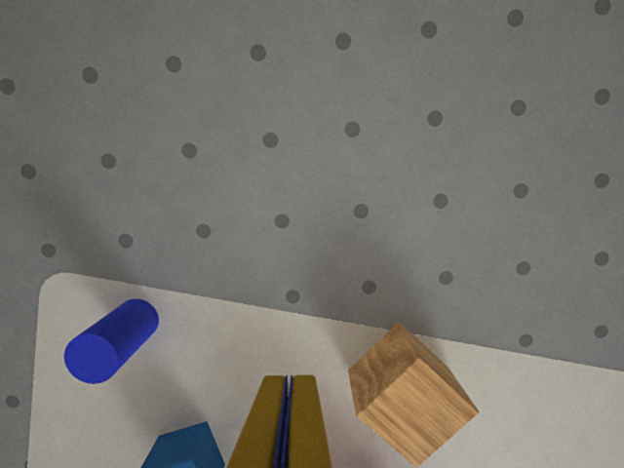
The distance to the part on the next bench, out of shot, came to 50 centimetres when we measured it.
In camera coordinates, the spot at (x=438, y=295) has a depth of 24 centimetres.
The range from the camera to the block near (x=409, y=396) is 20 centimetres.
